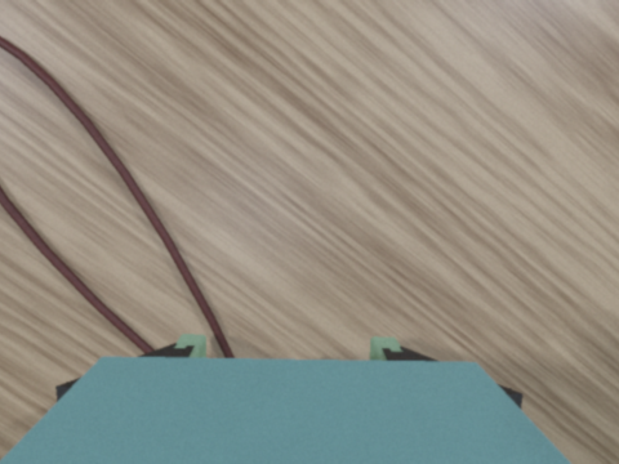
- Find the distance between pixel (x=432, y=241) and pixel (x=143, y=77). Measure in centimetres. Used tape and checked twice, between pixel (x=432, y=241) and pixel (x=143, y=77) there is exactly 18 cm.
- 18 cm.
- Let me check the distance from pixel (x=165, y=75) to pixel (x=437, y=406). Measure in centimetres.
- 19.2 cm.
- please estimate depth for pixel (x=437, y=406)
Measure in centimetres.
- 10.7 cm.
